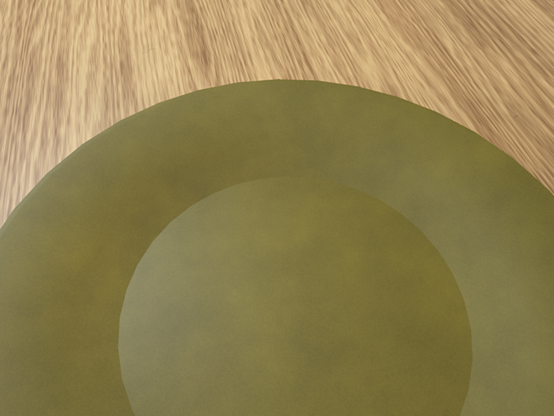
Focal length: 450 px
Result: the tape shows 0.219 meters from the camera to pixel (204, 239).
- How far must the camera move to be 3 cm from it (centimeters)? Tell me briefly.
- That comes to 18.9 cm.
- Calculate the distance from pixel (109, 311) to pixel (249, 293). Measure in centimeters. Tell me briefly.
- 6.1 cm
